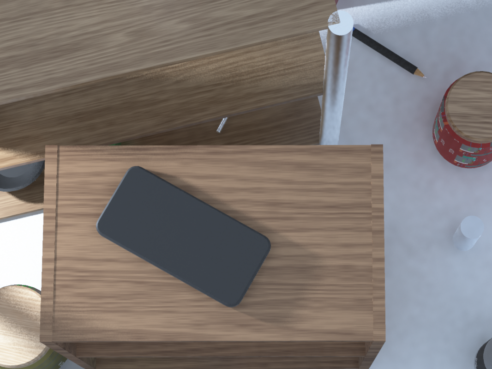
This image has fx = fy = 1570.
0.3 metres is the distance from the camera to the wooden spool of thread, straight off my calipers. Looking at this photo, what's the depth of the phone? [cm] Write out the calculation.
Real span ≈ 14.2 cm
Endpoints: (112, 196), (255, 276)
Span in the image = sqrt((255 - 112)^2 + (276 - 196)^2) = 164 px
Distance = focal length * real span / span in the image = 1570 * 14.2 / 164 = 135.9 cm
